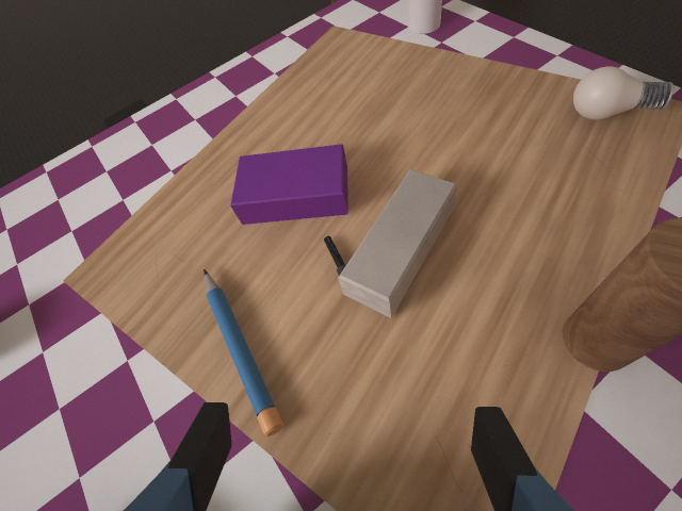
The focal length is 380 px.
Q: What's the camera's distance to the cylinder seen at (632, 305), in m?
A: 0.138
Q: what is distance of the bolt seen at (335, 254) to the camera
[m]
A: 0.234
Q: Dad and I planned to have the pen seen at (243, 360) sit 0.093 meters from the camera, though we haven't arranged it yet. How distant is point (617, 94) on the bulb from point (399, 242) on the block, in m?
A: 0.174
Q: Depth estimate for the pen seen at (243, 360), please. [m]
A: 0.203
